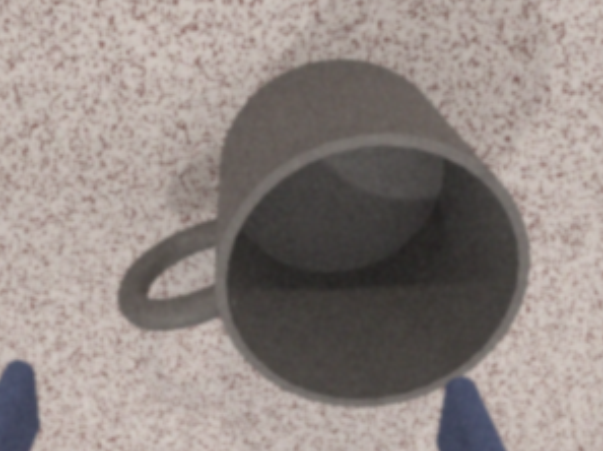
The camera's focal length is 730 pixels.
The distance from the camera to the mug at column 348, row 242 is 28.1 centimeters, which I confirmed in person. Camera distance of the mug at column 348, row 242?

The camera is 28.1 centimeters from the mug at column 348, row 242.

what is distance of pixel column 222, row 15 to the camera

24.4 centimeters.

